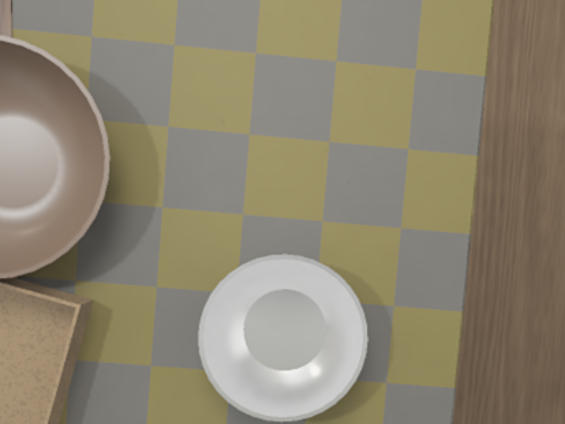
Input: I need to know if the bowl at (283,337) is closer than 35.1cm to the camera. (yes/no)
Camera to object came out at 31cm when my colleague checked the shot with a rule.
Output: yes
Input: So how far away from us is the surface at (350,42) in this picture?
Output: 31.3cm
